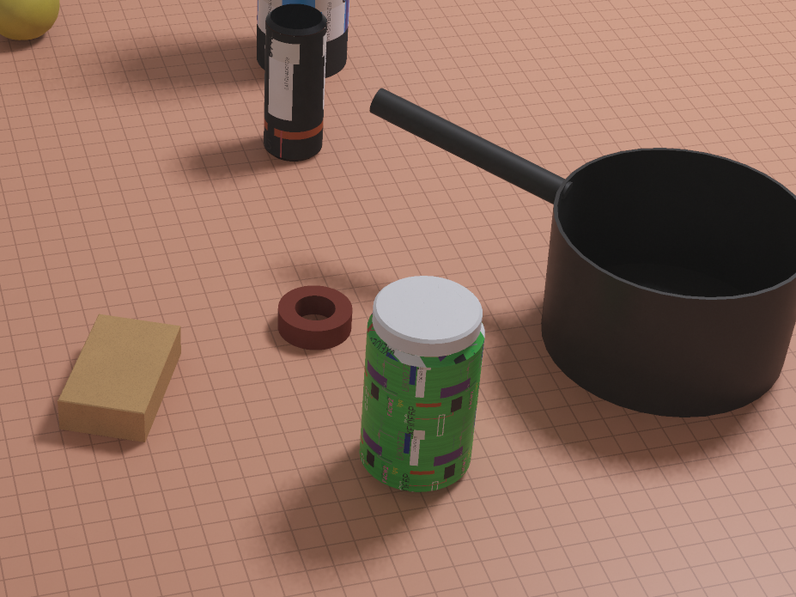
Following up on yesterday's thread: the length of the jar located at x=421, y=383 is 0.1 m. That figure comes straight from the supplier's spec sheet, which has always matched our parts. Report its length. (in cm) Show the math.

Physical size = 10.0 cm, as given
There's nothing to calculate: the length is 10.0 cm.
